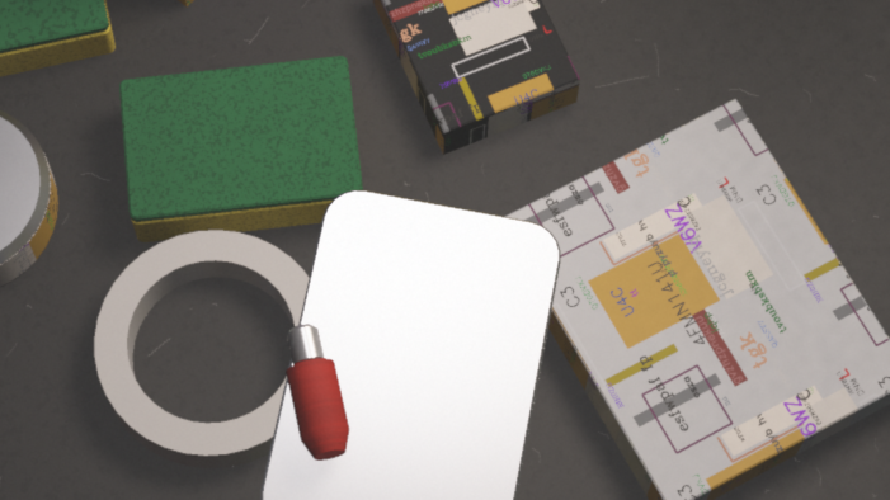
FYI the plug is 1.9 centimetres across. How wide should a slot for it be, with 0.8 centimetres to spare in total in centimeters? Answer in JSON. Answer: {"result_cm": 2.7}
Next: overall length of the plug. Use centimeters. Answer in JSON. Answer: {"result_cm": 5.5}
